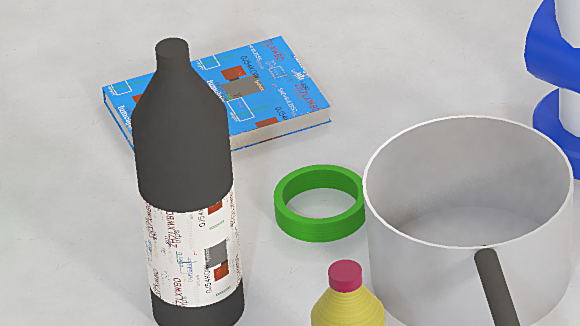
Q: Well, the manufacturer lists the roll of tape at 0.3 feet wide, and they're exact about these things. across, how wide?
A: 0.3 feet
